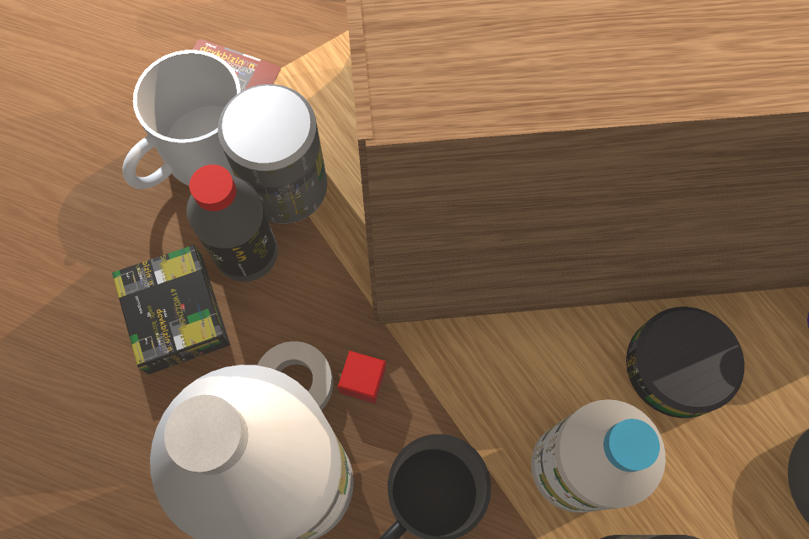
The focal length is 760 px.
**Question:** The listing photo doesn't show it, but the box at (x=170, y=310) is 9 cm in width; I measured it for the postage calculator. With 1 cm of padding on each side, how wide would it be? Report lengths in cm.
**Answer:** 11 cm.

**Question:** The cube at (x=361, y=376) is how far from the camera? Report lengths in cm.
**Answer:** 74 cm.

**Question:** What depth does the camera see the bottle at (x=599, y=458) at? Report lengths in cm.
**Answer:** 59 cm.

